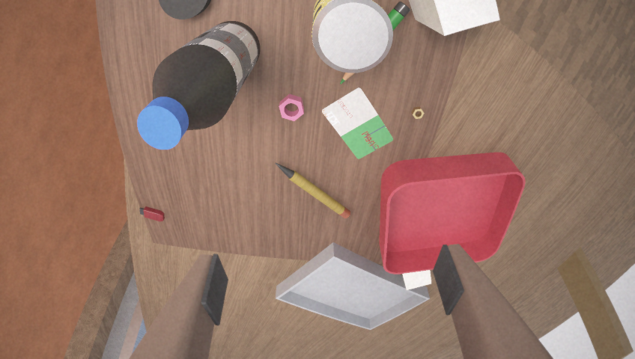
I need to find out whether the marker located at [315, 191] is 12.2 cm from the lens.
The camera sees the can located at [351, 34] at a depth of 17.8 cm.
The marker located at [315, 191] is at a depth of 41.8 cm.
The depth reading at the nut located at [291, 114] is 35.2 cm.
